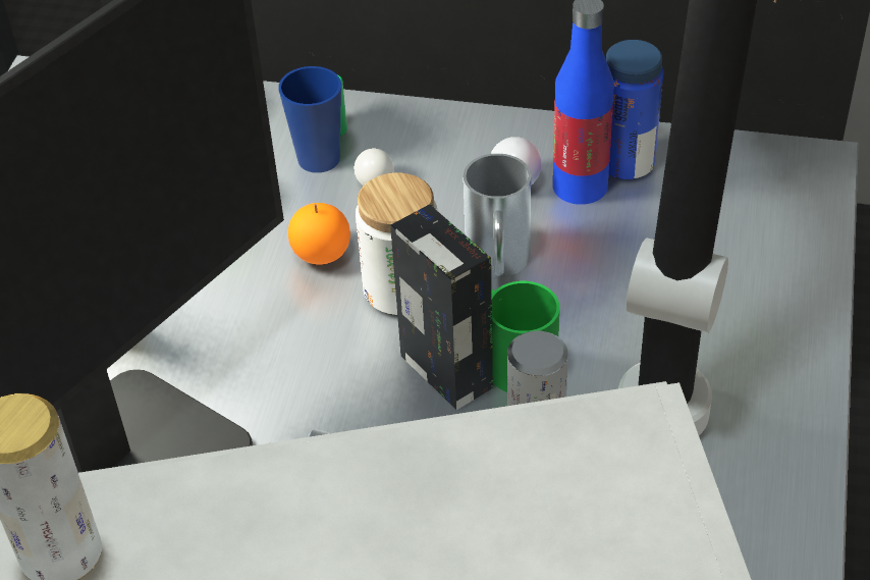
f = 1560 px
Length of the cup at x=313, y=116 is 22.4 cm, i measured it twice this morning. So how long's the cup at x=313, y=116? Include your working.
Physical size ≈ 22.4 cm (from the question)
No estimate is needed, so the answer is 22.4 cm.
